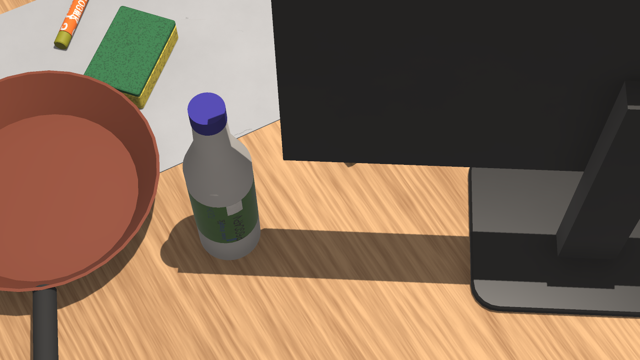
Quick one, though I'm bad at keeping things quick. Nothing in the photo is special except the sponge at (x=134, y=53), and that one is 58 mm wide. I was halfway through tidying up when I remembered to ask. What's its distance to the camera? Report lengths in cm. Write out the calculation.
Real size = 5.8 cm (from the question)
Edges: (104, 36), (163, 68)
Apparent size = √((163 − 104)² + (68 − 36)²) = 67 px
Focal length ≈ 1070 px
Distance from the camera = focal length × real size / apparent size = 1070 × 5.8 / 67 = 92.6 cm
